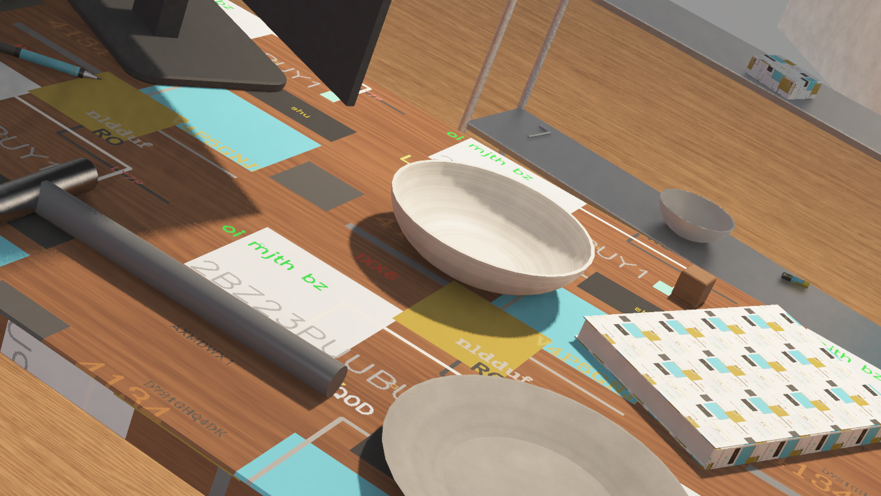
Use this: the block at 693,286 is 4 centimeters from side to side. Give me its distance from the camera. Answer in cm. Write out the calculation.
Actual size ≈ 4.0 cm (given)
Edge pixels: (679, 277), (708, 294)
Size in pixels = sqrt((708 - 679)^2 + (294 - 277)^2) = 34 px
Focal length ≈ 1480 px
Distance from the camera = focal length * actual size / size in pixels = 1480 * 4.0 / 34 = 174.1 cm
